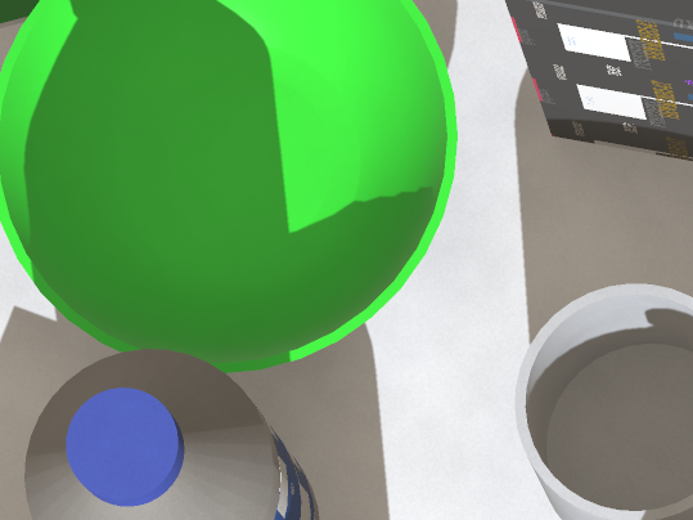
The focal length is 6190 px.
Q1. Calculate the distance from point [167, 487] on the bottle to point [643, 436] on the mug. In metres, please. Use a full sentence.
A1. The segment joining point [167, 487] on the bottle and point [643, 436] on the mug has a length of 0.2 m.

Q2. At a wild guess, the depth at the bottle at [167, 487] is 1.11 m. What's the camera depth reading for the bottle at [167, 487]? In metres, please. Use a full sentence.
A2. Measured from the camera, the bottle at [167, 487] is 1.64 m away.

